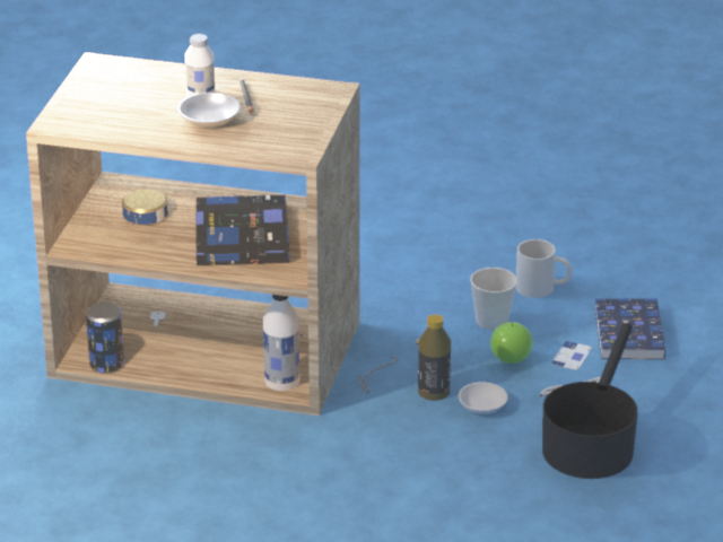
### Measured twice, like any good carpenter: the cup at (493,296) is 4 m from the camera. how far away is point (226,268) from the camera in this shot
3.77 m.

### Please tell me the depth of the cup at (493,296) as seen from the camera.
4 m.

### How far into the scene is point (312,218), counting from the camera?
3.64 m.

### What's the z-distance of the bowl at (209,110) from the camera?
3.74 m.

